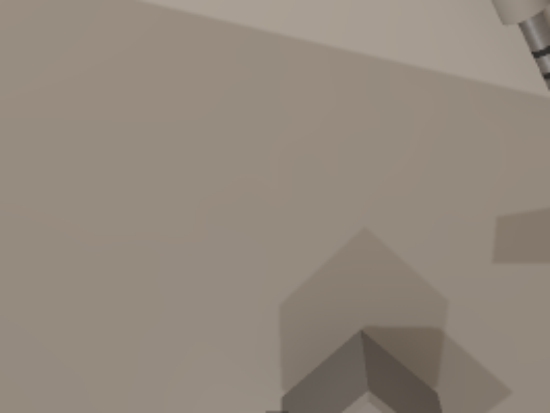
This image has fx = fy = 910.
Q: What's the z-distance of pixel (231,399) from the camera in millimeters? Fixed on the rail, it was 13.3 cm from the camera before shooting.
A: 133mm
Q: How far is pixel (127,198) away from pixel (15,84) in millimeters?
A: Approximately 19mm
